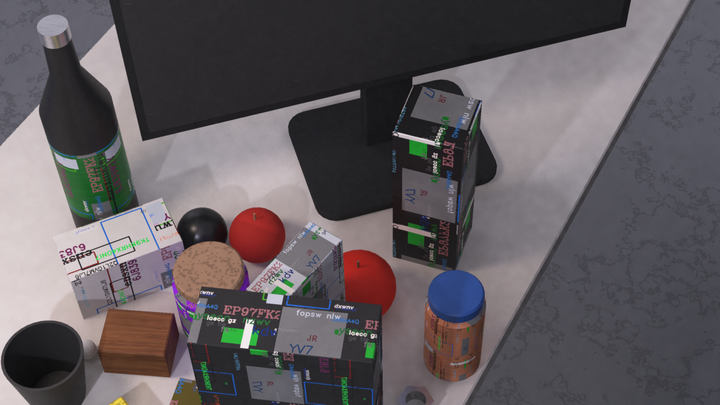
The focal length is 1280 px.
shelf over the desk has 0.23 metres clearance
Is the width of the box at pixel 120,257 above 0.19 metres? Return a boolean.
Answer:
false
